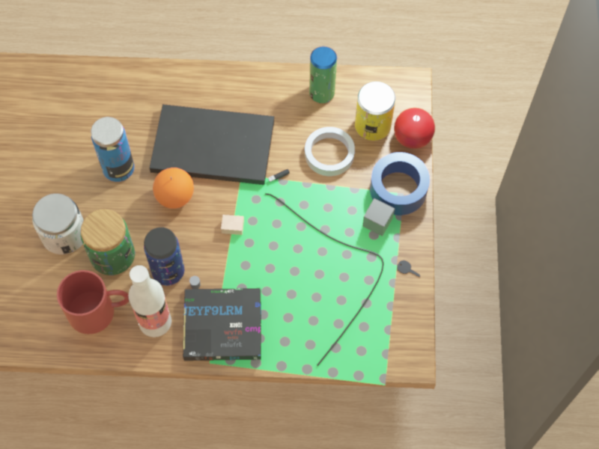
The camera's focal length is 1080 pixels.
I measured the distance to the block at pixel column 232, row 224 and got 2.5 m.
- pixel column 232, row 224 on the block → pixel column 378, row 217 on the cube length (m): 0.34
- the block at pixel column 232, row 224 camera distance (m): 2.5
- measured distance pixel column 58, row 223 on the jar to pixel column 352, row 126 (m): 0.75
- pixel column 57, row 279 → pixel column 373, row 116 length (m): 0.82
